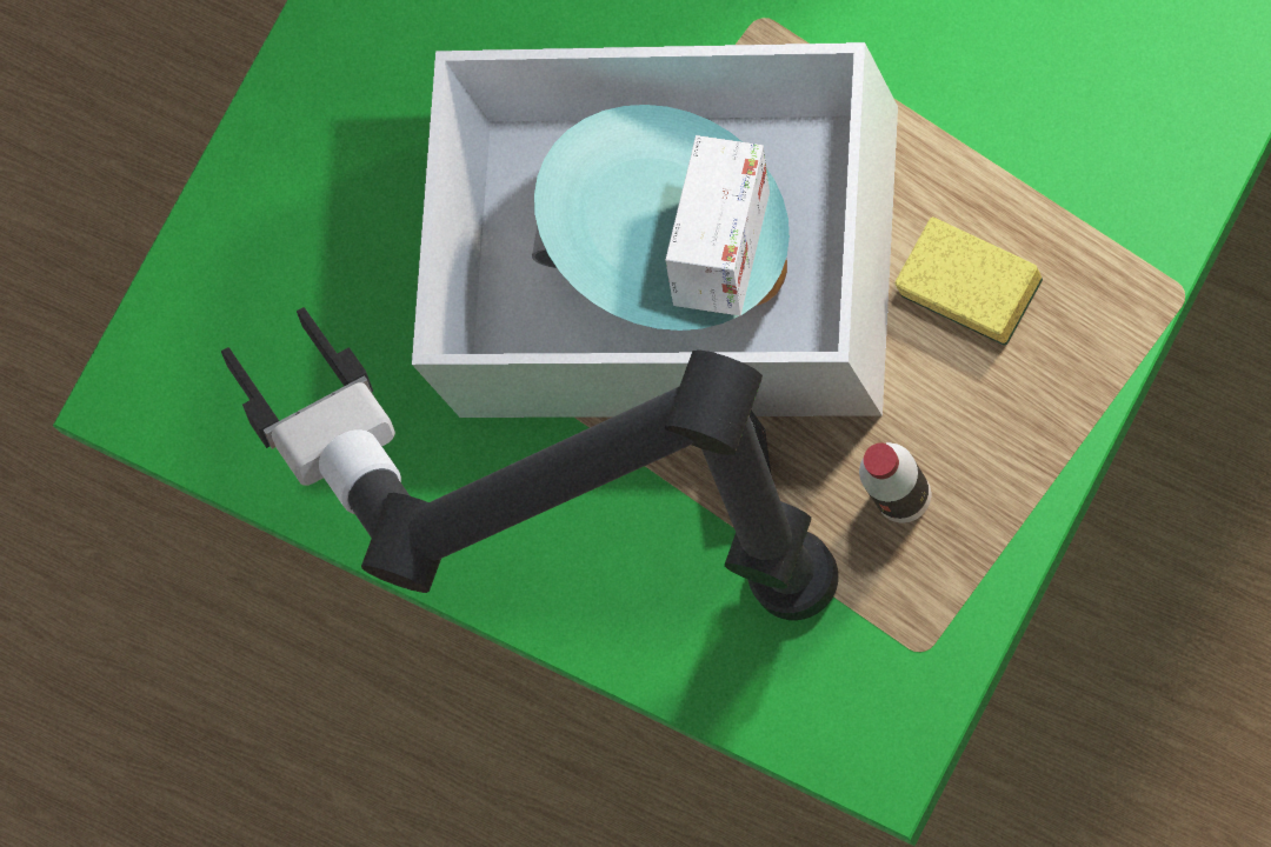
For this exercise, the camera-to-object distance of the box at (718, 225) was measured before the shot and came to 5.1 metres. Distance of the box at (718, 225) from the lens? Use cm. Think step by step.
Distance from the camera = 510.0 cm (as stated)
No estimate is needed, so the answer is 510.0 cm.
